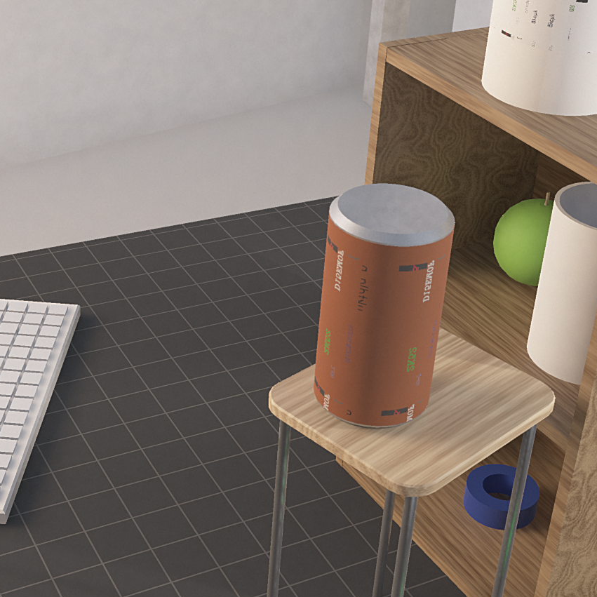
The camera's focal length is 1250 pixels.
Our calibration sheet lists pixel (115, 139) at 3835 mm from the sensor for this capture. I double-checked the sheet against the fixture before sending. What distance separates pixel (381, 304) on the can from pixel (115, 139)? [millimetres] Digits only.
3281
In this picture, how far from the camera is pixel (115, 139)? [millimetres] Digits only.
3835
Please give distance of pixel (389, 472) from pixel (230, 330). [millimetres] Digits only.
555
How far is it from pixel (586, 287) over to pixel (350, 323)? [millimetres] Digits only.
206
